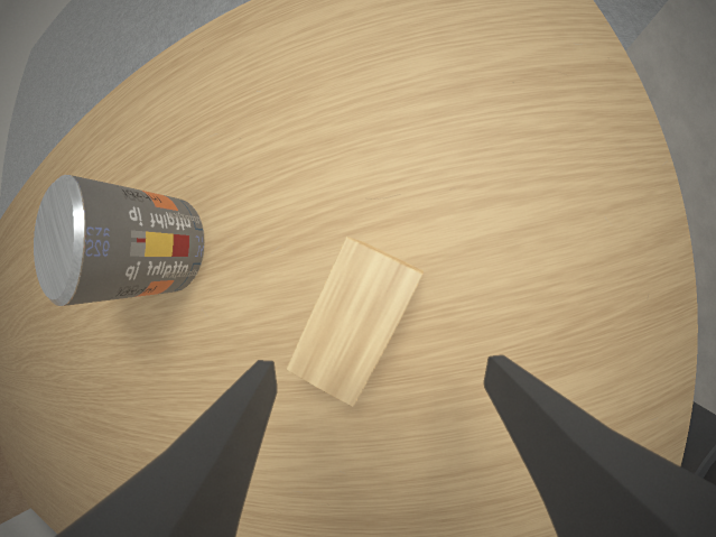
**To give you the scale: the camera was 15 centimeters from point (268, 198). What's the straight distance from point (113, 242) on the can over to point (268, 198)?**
about 7.6 centimeters

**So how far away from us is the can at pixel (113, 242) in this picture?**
about 9.7 centimeters

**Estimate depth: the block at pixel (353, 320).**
about 10.9 centimeters

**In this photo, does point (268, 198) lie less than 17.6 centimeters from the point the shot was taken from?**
yes

